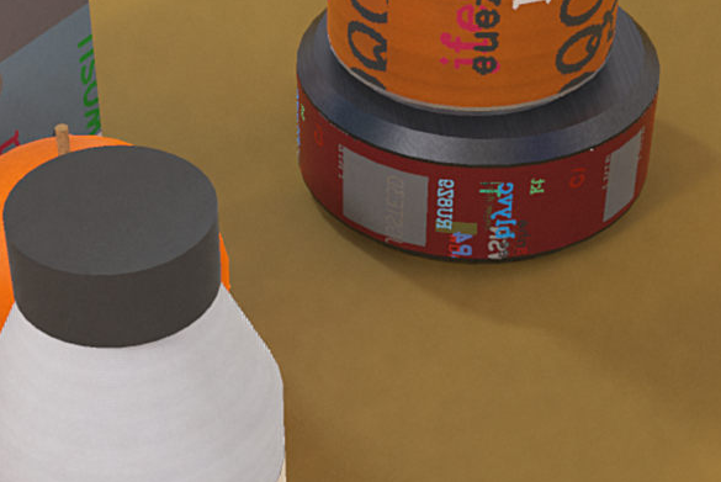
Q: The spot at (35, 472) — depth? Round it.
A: The camera is 11 inches from the spot at (35, 472).
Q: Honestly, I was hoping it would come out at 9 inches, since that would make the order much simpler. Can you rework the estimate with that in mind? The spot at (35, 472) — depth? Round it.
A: It's 11 inches away.
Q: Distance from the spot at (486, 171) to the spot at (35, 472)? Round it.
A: I get 7 inches.
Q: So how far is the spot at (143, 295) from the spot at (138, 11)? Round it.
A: The distance is about 11 inches.
